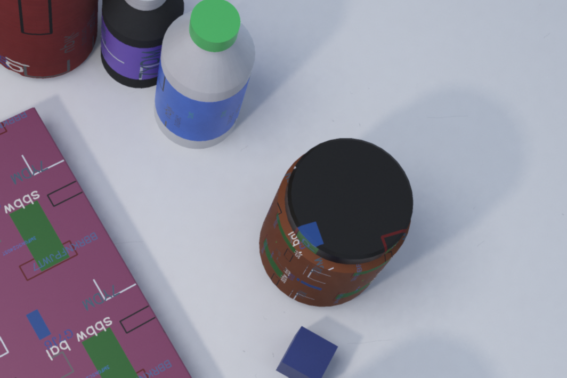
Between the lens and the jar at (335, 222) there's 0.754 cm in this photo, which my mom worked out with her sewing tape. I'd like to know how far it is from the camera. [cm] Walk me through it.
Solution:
0.754 cm can't be right, so I'll go by the picture.
True span ≈ 8.2 cm
Edges: (276, 193), (395, 252)
Span in the image = √((395 − 276)² + (252 − 193)²) = 133 px
Focal length ≈ 1220 px
Depth = focal length × true span / span in the image = 1220 × 8.2 / 133 = 75.2 cm
